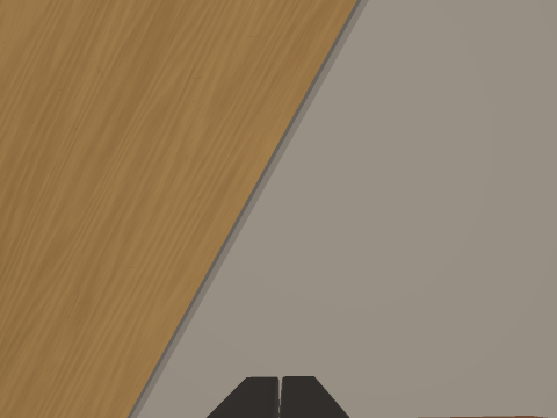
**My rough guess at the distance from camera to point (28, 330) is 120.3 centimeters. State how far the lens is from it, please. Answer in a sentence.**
I'd estimate 92.4 centimeters.

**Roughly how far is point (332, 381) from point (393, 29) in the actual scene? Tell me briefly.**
approx 12.6 centimeters

